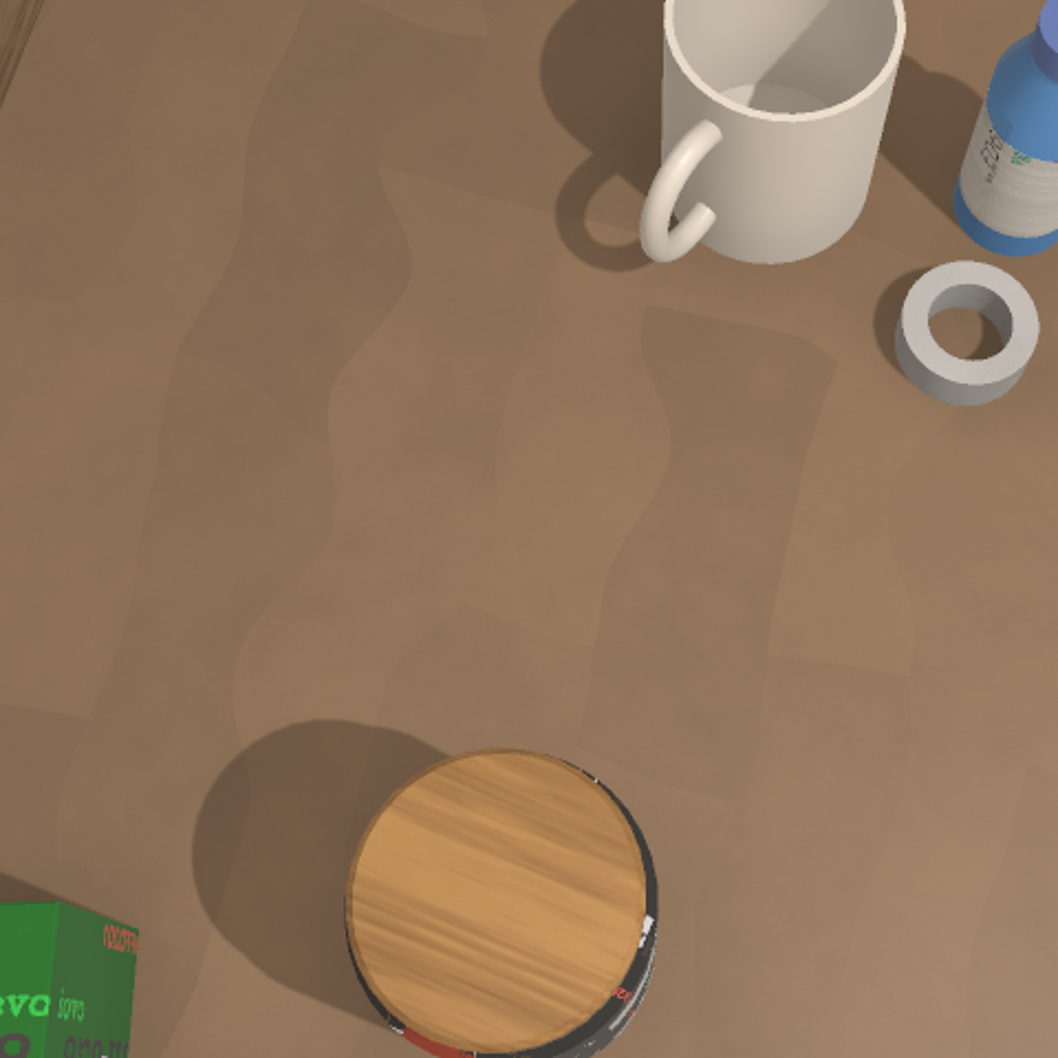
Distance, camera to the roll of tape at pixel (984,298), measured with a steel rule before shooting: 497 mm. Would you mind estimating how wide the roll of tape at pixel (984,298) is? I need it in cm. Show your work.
Distance from the camera = 49.7 cm (given)
Opposite edges: (903, 302), (1026, 363)
Size in pixels = √((1026 − 903)² + (363 − 302)²) = 137 px
Focal length ≈ 1620 px
Physical size = distance from the camera × size in pixels ÷ focal length = 49.7 × 137 ÷ 1620 = 4.2 cm
